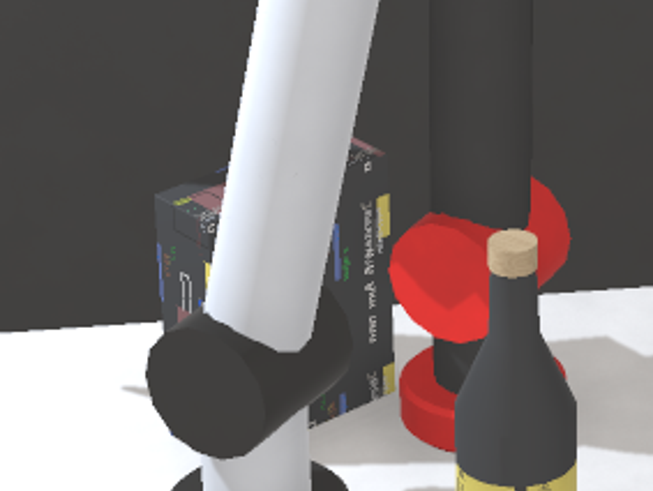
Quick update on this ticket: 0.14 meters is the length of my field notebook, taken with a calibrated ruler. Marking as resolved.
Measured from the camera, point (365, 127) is 2.87 meters away.
